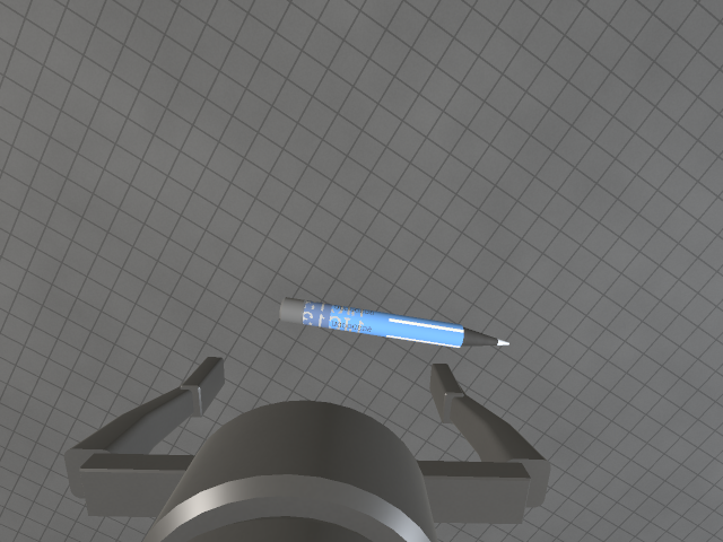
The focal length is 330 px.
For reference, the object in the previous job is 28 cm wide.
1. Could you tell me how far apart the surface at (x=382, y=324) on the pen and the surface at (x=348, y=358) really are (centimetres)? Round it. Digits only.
3
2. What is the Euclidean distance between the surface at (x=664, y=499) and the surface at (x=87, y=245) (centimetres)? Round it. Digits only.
30
